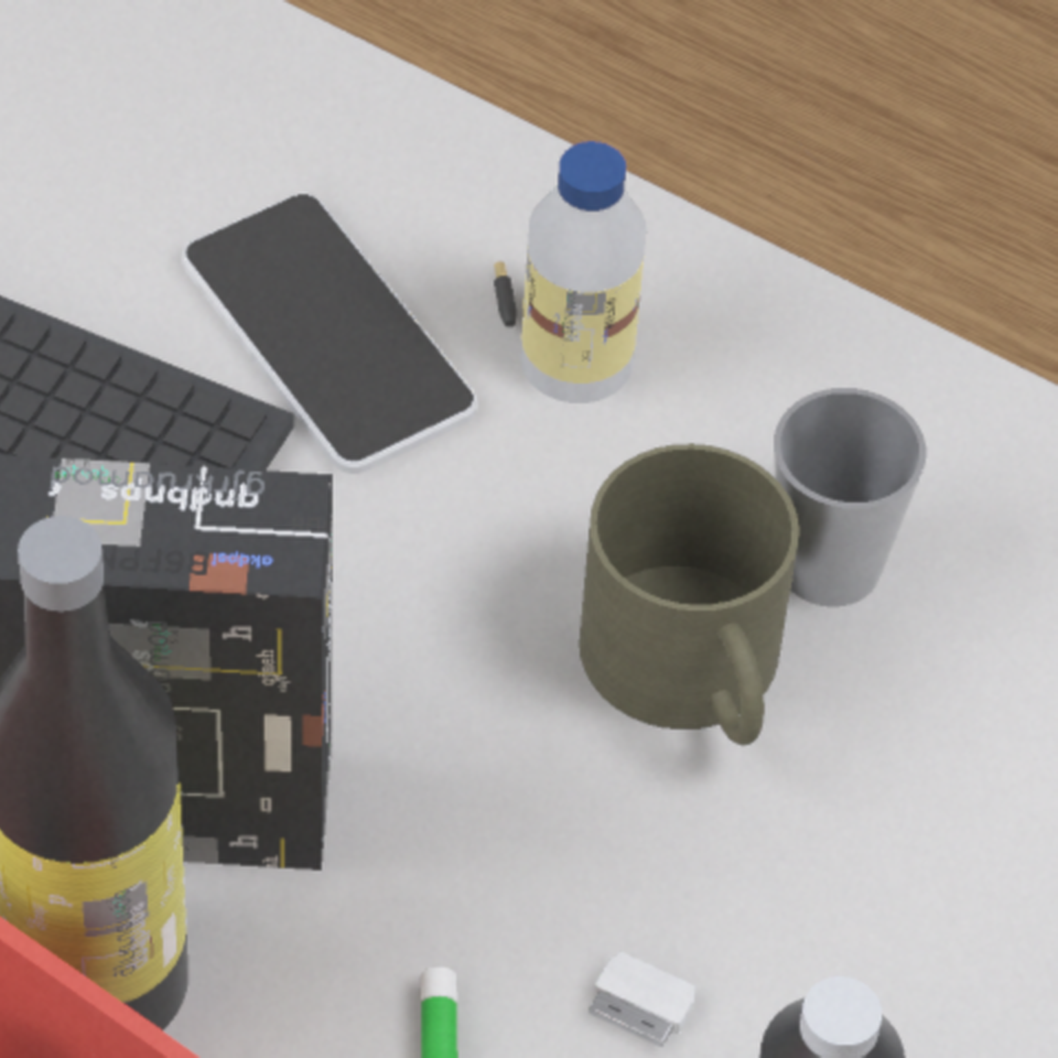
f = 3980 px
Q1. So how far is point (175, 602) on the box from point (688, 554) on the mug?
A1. 0.32 m

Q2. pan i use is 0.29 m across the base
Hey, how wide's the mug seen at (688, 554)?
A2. 0.09 m

